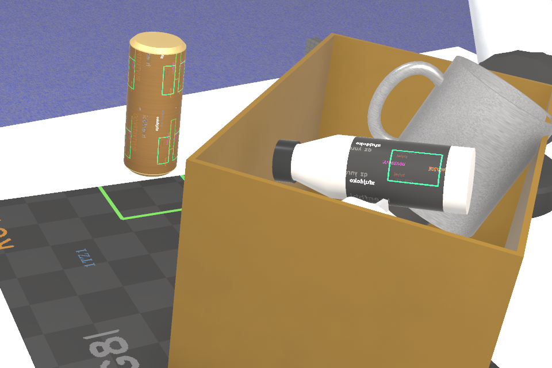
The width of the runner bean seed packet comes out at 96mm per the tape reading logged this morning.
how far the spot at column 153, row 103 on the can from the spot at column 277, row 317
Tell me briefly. Somewhere around 332mm.
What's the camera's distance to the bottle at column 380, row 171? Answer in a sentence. It's 558mm away.
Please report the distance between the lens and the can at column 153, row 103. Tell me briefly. Close to 797mm.
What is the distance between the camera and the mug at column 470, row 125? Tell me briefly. Maybe 599mm.
